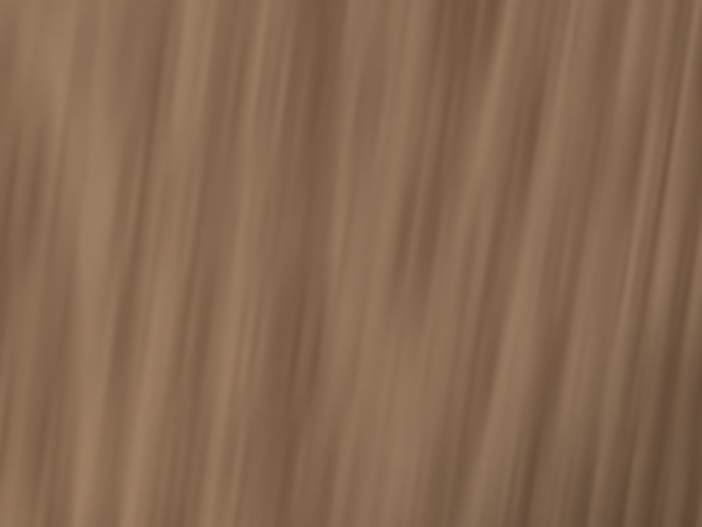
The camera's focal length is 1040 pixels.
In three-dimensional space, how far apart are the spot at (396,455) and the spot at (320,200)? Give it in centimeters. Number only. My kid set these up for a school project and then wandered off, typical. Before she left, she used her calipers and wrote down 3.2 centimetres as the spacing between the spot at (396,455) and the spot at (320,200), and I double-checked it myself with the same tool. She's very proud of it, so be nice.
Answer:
3.2
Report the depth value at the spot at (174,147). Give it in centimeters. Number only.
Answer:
11.5
